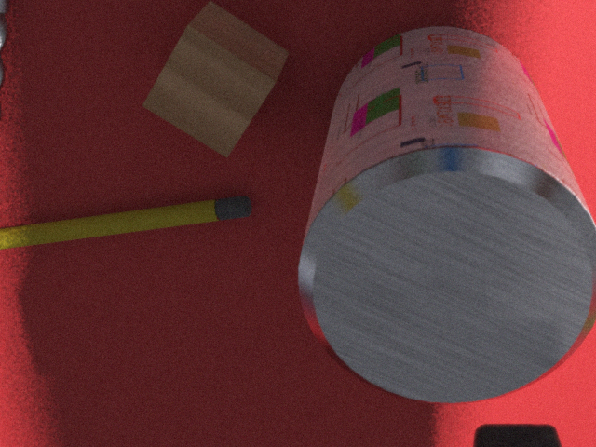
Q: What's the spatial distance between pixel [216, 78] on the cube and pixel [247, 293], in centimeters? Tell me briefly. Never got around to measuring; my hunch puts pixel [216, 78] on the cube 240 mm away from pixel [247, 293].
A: Somewhere around 10.8 cm.
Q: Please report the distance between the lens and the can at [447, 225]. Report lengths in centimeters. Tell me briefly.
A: Close to 17.8 cm.
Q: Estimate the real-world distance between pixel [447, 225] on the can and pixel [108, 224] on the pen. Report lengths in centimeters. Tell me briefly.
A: My estimate is 17 cm.
